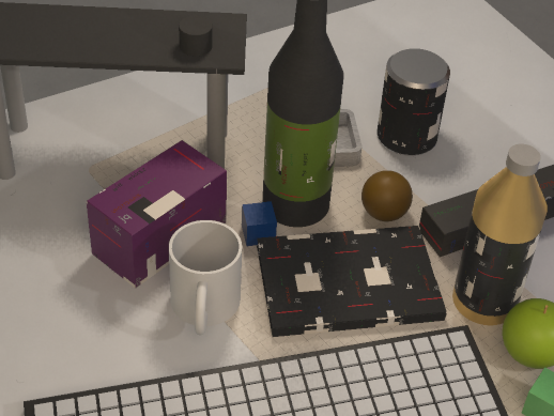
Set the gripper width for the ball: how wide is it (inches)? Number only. 2.2
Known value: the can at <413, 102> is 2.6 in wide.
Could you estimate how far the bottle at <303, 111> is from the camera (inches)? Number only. 38.6
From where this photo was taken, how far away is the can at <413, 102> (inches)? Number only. 44.2
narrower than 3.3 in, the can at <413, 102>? Yes.
